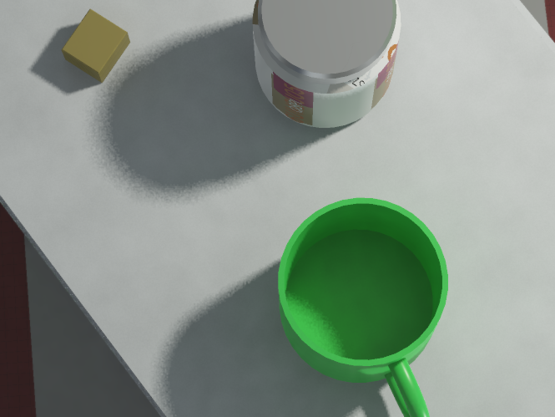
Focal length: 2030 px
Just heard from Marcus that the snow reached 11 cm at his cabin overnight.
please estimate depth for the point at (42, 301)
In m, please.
~1.592 m
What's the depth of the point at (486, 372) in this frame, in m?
~1.092 m
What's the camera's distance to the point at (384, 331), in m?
~1.092 m
